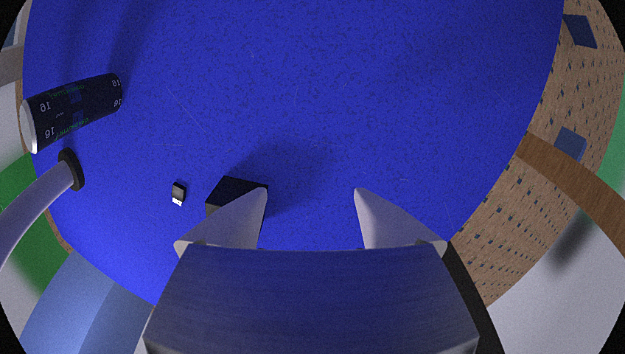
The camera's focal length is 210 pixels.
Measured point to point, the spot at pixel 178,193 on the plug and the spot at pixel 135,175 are 8.5 centimetres apart.
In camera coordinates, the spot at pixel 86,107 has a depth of 11.3 centimetres.
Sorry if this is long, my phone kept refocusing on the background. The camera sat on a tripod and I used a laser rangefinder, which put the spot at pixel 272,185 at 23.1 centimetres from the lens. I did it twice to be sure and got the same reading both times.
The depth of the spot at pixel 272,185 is 23.1 centimetres.
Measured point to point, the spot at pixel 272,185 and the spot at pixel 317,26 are 16.9 centimetres apart.
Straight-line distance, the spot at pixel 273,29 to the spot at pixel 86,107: 21 centimetres.
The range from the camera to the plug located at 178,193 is 23 centimetres.
